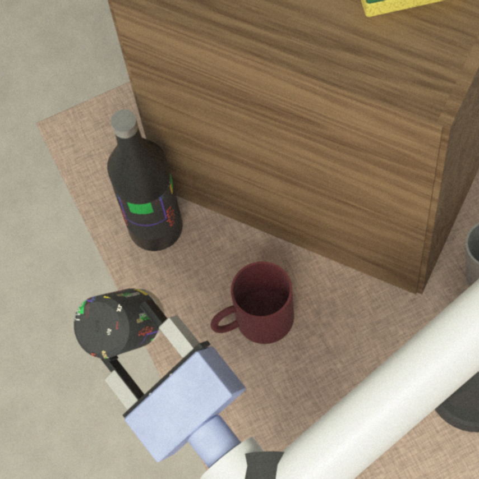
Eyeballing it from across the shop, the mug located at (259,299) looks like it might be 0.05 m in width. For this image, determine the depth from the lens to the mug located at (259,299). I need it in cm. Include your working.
Physical size ~ 8.7 cm
Opposite edges: (231, 294), (293, 310)
Size in the image = sqrt((293 - 231)**2 + (310 - 294)**2) = 64 px
Focal length ~ 1290 px
Distance from the camera = focal length * physical size / size in the image = 1290 * 8.7 / 64 = 175.4 cm
